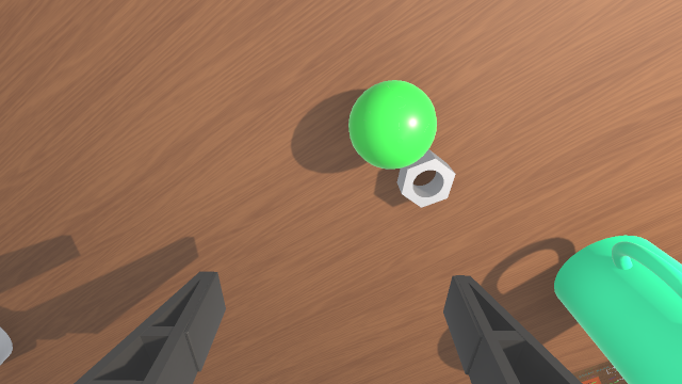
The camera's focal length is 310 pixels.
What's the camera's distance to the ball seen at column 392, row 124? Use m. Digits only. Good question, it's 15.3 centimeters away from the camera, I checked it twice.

0.153

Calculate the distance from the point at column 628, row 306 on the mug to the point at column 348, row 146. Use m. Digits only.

0.224

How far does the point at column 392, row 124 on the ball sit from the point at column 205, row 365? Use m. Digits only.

0.321

